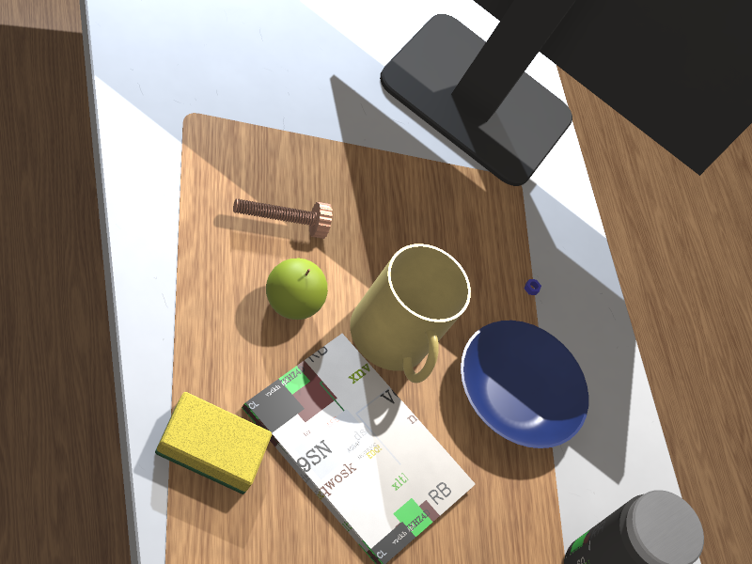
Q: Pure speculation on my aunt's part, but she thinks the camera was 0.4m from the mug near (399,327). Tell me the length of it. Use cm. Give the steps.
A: Depth ≈ 143.8 cm
Endpoints: (379, 365), (442, 250)
Size in the image = √((442 − 379)² + (365 − 250)²) = 131 px
Focal length ≈ 1390 px
Physical size = depth × size in the image / focal length = 143.8 × 131 / 1390 = 13.6 cm
